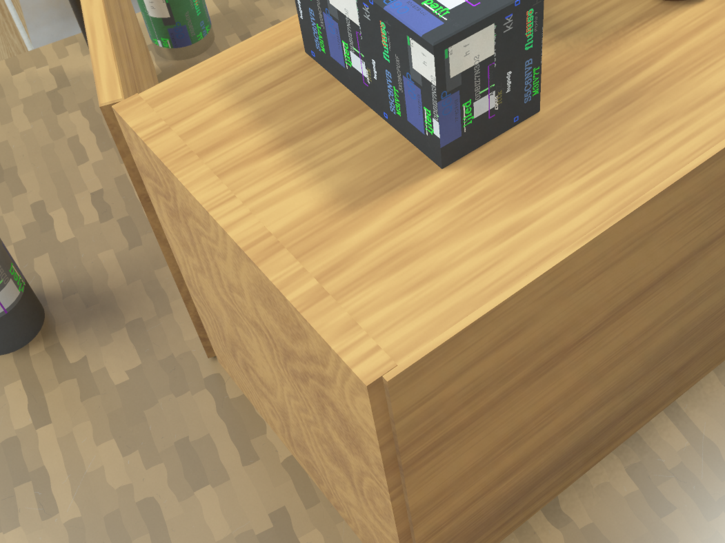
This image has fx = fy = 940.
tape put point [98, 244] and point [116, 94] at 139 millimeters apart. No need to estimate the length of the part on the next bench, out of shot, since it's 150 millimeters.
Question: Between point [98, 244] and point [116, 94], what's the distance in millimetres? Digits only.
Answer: 139

